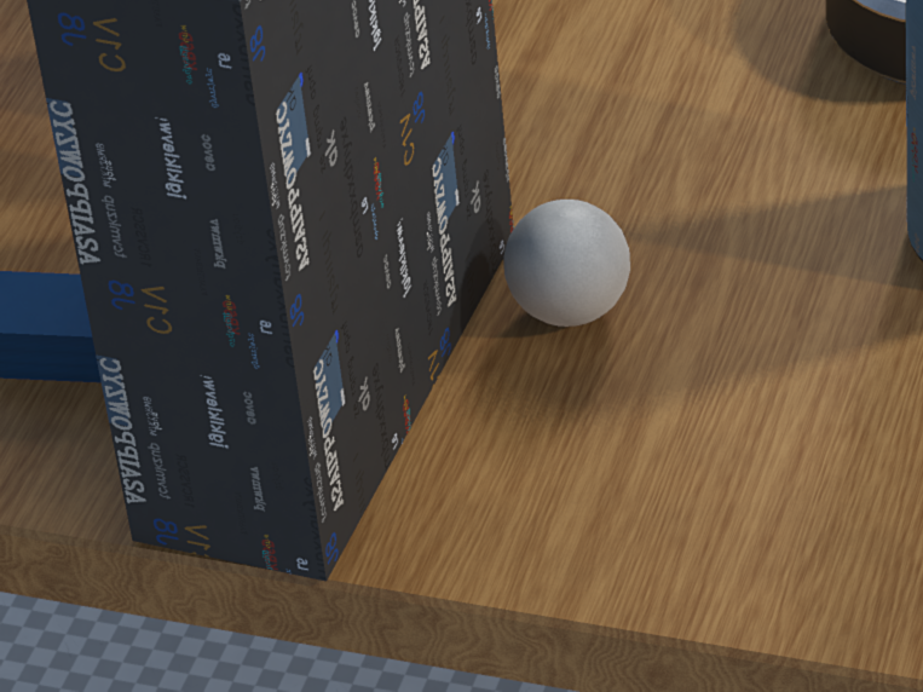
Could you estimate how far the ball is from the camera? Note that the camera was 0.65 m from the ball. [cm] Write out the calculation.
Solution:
Distance from the camera ≈ 65.0 cm (your figure)
So the depth is 65.0 cm.
